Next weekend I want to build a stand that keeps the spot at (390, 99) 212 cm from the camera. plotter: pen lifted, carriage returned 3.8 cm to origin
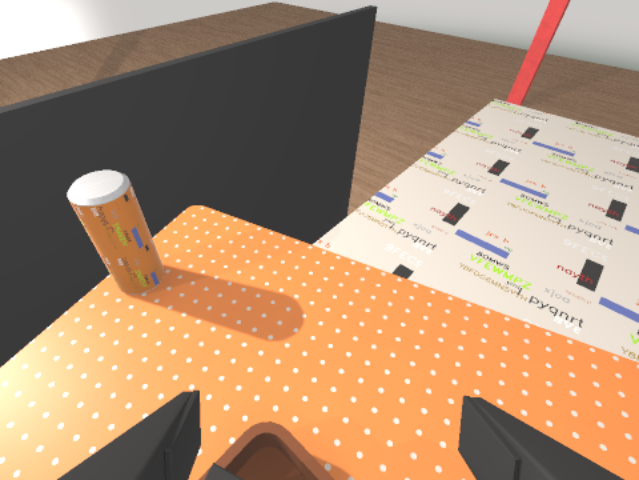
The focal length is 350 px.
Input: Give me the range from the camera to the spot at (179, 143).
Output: It's about 61.2 cm away.
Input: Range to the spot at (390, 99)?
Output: 270.2 cm, roughly.
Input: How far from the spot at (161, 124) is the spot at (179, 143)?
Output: Estimated: 5 cm.
